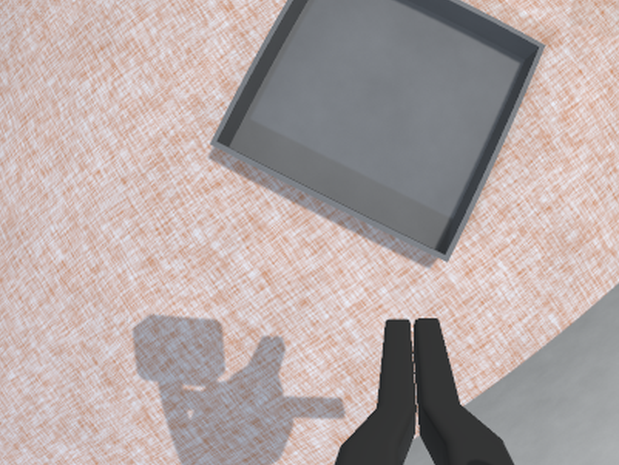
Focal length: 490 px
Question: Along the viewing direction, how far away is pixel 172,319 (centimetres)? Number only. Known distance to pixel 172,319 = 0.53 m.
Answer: 53

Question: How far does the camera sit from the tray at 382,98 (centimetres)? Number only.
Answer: 48.9

